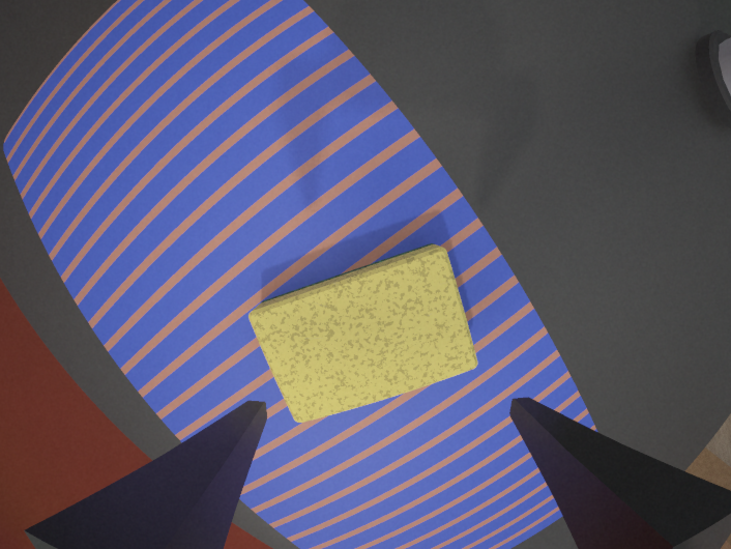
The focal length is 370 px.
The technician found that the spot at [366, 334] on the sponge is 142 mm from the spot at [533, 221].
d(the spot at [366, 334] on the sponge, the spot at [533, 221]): 142 mm
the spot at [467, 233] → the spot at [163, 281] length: 222 mm
